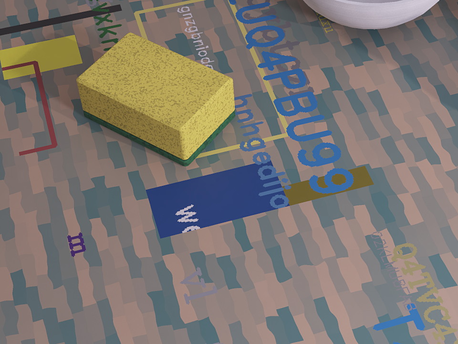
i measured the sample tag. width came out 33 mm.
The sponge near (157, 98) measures 71 mm across.
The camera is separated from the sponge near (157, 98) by 727 mm.
